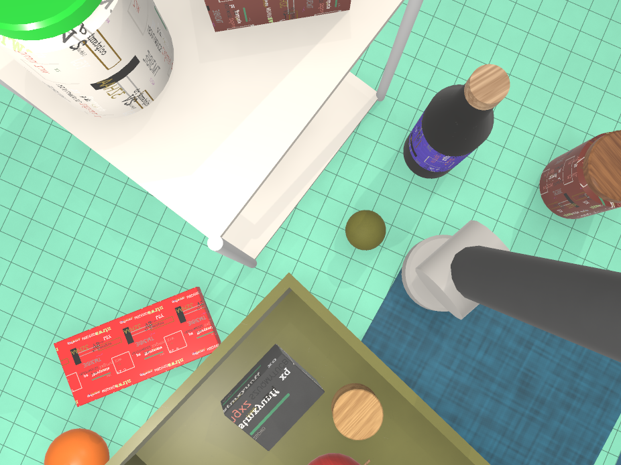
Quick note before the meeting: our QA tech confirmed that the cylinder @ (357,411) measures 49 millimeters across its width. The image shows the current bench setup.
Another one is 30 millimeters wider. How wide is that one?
Going by the figure you gave, it's 79 millimeters.
